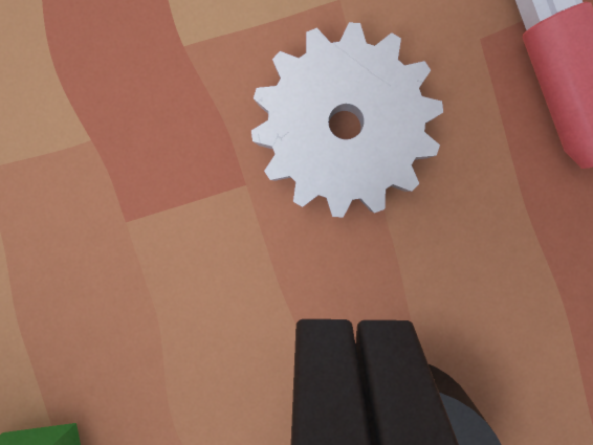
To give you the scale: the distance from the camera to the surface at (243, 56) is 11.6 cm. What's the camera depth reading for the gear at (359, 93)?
10.5 cm
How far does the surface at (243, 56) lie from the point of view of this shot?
11.6 cm
